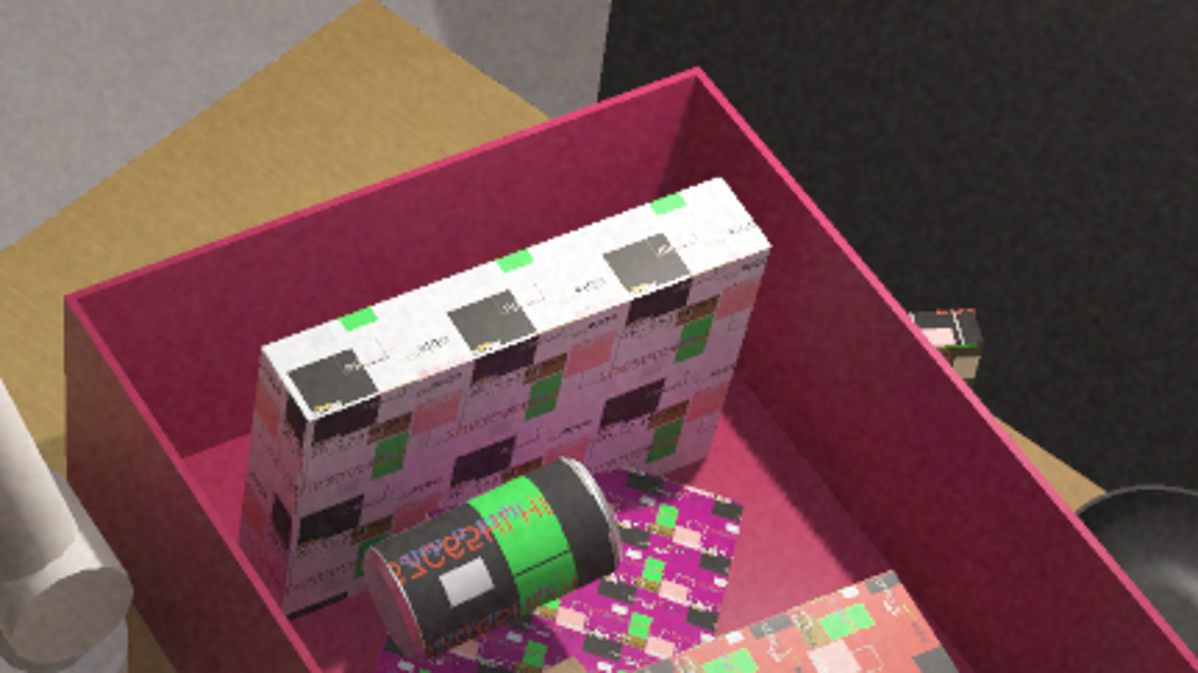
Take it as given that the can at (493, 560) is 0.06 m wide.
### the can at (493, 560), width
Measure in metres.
0.06 m

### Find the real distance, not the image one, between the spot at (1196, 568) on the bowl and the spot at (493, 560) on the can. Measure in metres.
around 0.42 m

